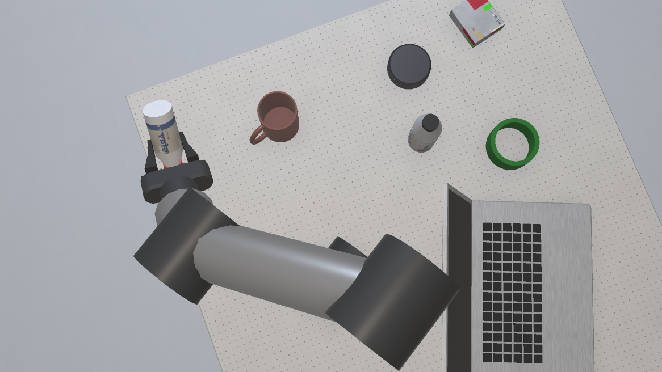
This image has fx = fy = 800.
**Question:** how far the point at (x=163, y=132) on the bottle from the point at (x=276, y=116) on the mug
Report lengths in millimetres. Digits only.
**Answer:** 423

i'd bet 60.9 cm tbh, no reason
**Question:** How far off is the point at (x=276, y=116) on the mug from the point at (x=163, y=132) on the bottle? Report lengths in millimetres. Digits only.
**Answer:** 423

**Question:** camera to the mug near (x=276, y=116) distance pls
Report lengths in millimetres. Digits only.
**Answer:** 1581

